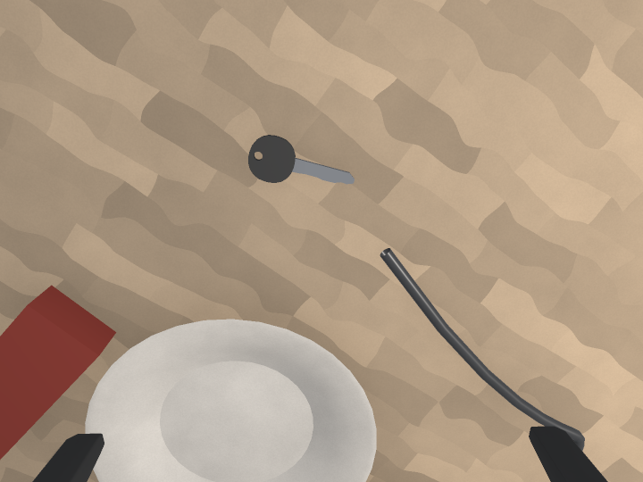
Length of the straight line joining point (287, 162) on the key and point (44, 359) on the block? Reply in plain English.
In the real scene, point (287, 162) on the key and point (44, 359) on the block are separated by 5.8 inches, point to point.
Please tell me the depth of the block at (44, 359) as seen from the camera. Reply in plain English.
The range from the camera to the block at (44, 359) is 8.6 inches.
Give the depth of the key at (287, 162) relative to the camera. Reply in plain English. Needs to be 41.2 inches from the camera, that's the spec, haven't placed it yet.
Along the camera's viewing axis, the key at (287, 162) is 8.2 inches out.
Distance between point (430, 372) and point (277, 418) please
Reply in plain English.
Going straight from point (430, 372) to point (277, 418) covers 3.4 inches.
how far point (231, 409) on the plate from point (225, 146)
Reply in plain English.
A string stretched from point (231, 409) on the plate to point (225, 146) would measure 5.5 inches.
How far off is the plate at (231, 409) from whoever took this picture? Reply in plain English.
The depth of the plate at (231, 409) is 9.9 inches.
